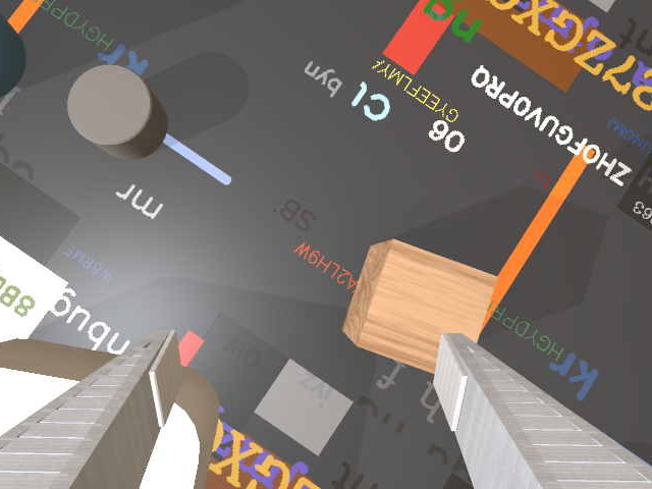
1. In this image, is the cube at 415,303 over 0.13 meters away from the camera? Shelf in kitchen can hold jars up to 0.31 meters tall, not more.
Yes.
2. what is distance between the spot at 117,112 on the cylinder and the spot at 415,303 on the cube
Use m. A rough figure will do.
0.17 meters.
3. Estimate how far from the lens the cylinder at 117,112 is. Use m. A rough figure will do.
0.19 meters.
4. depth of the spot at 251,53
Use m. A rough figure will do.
0.23 meters.
